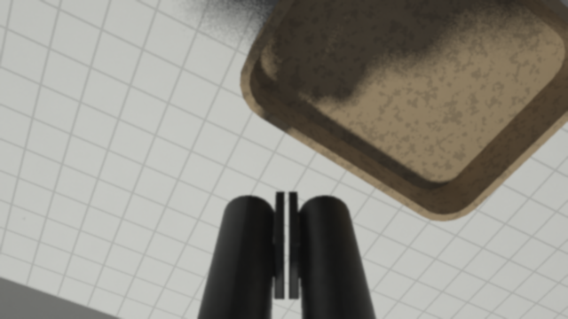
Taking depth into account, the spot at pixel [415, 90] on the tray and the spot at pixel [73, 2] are 4.7 inches apart.
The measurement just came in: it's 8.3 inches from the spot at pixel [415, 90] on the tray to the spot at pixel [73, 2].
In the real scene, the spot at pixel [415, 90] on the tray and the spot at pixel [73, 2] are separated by 8.3 inches, point to point.
